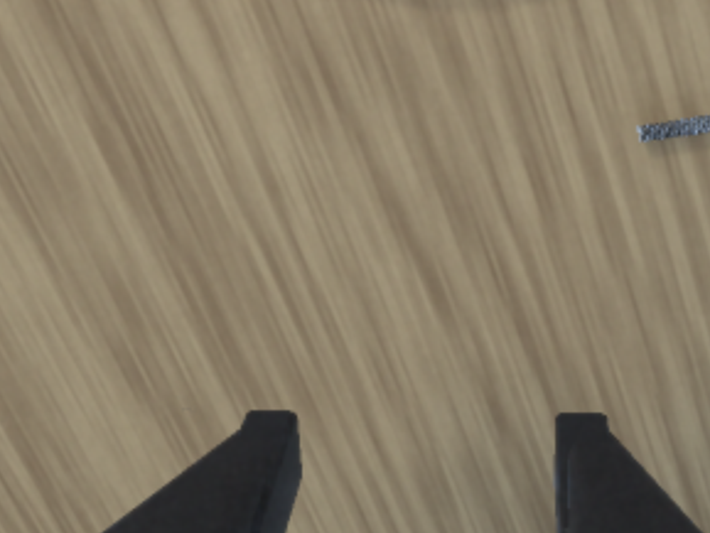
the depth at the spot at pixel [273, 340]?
20 cm.
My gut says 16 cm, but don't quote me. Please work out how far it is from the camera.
20 cm.
